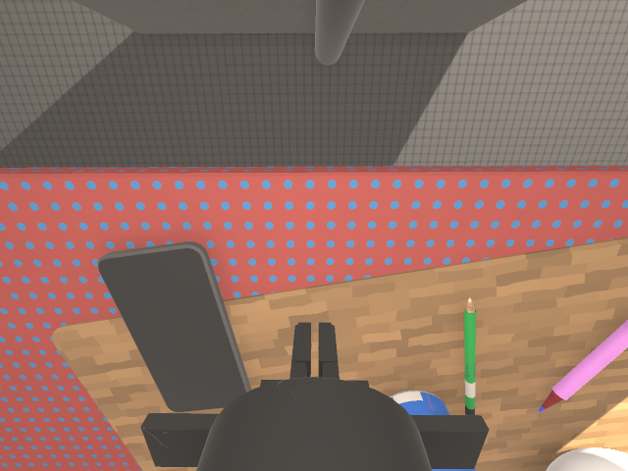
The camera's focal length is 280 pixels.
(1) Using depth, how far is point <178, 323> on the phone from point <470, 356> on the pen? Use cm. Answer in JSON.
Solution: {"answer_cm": 22.8}
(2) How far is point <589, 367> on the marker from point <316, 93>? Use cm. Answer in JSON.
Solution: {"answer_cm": 99.9}
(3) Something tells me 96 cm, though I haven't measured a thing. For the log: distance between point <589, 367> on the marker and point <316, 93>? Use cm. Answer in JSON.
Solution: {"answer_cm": 99.9}
